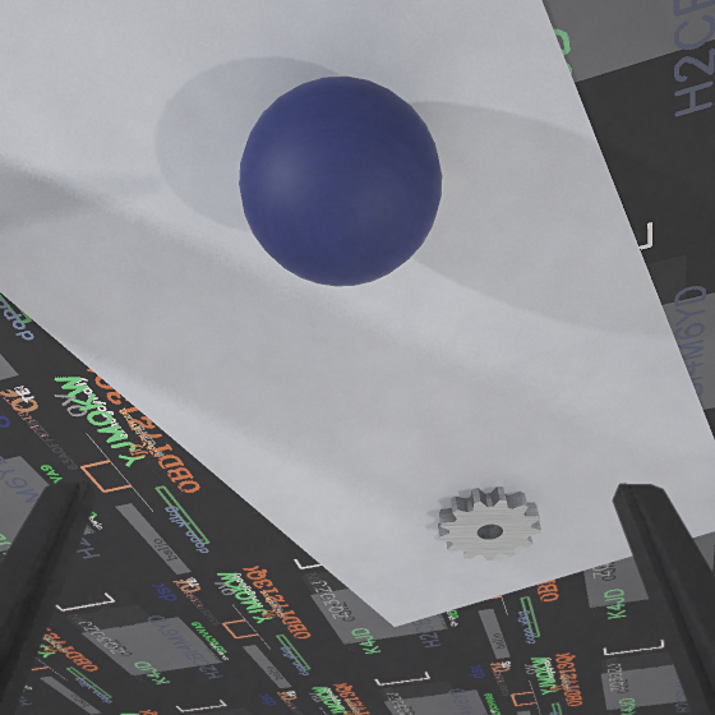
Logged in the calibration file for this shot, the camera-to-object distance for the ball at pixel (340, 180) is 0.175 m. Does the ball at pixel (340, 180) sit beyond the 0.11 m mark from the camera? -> Yep.
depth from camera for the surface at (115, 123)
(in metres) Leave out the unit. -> 0.226
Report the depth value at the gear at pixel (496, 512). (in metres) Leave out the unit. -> 0.354
